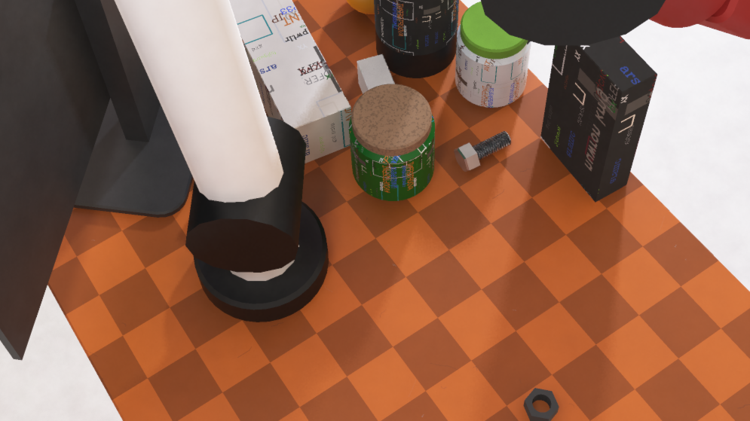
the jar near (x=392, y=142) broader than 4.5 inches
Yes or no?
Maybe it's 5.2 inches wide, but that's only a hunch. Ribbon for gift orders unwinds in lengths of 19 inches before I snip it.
No

